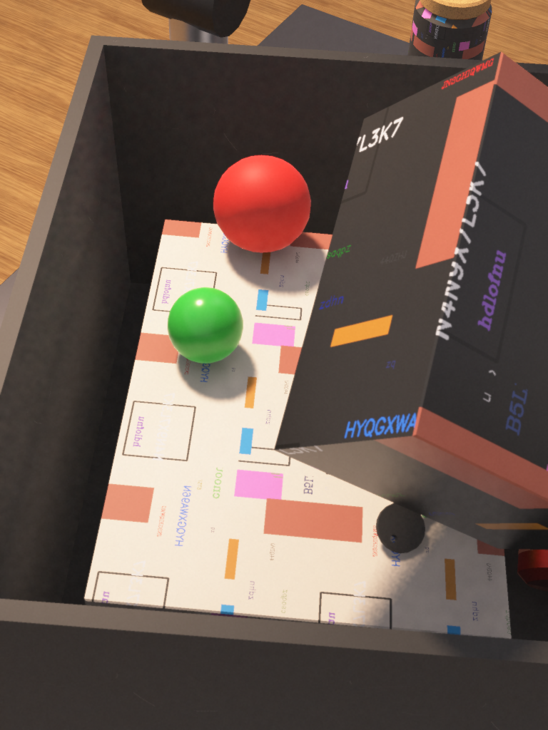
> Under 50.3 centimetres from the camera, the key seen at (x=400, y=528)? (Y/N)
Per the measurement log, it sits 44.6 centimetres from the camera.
Y
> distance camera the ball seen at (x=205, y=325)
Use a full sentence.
Measured from the camera, the ball seen at (x=205, y=325) is 48.4 centimetres away.
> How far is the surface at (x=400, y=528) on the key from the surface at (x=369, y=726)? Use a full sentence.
The Euclidean distance from the surface at (x=400, y=528) on the key to the surface at (x=369, y=726) measures 8.1 centimetres.
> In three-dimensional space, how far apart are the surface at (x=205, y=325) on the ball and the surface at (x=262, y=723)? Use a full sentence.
The distance from the surface at (x=205, y=325) on the ball to the surface at (x=262, y=723) is 17.3 centimetres.
